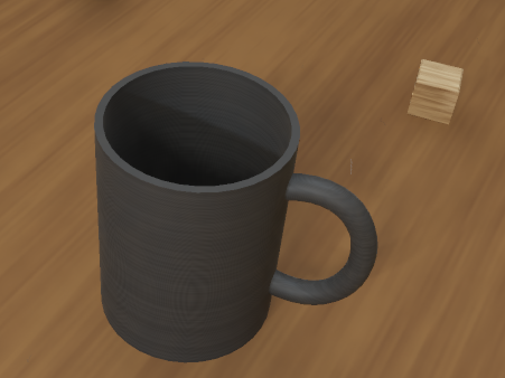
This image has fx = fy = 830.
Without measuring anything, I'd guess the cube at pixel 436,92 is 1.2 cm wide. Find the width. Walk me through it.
Distance from the camera ≈ 45.0 cm
Endpoints: (415, 86), (457, 97)
Apparent size = sqrt((457 - 415)^2 + (97 - 86)^2) = 43 px
Actual size = distance from the camera * apparent size / focal length = 45.0 * 43 / 830 = 2.3 cm
